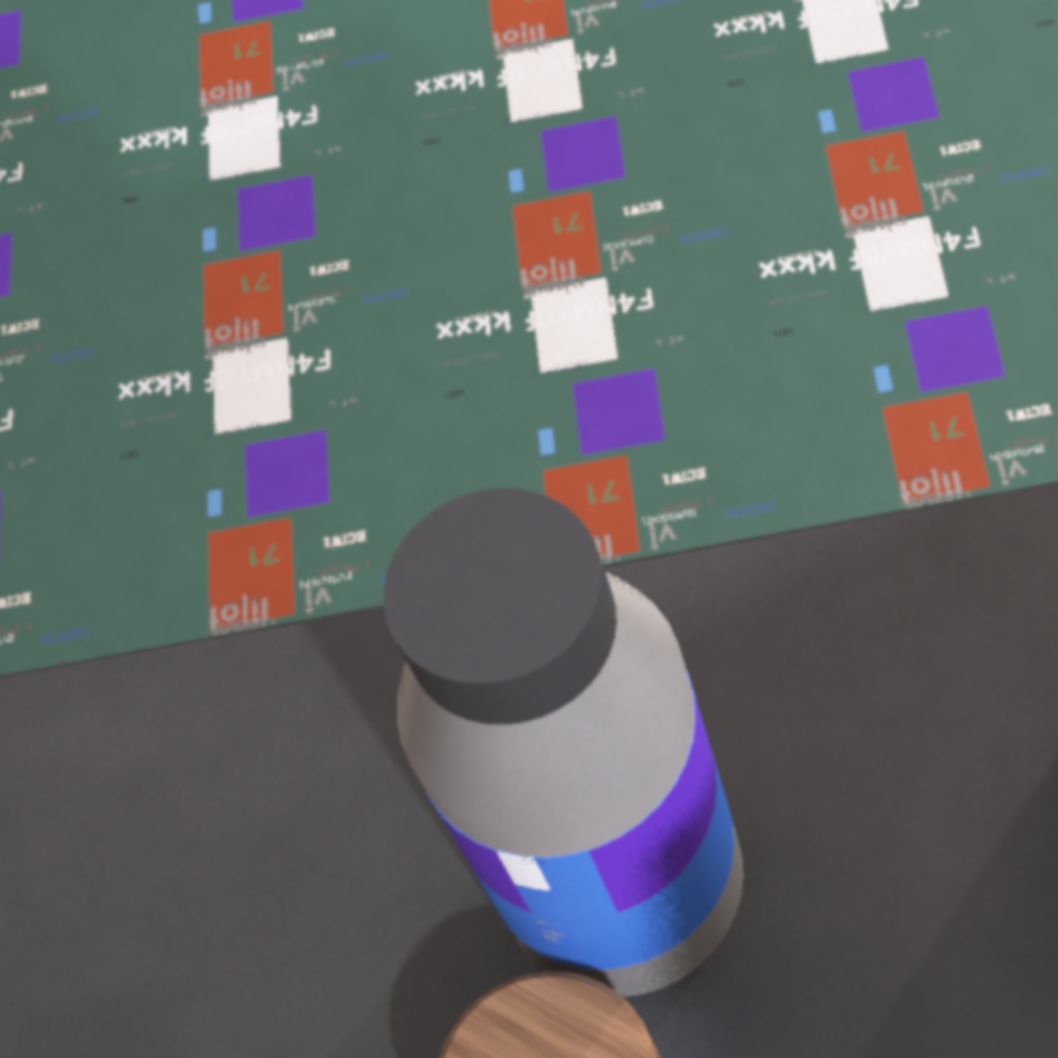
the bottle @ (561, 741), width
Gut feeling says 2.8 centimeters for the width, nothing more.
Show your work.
Distance from the camera ≈ 31.3 cm
Edge pixels: (424, 787), (694, 697)
Size in pixels = √((694 - 424)² + (787 - 697)²) = 285 px
Focal length ≈ 2160 px
True size = distance from the camera × size in pixels / focal length = 31.3 × 285 / 2160 = 4.1 cm
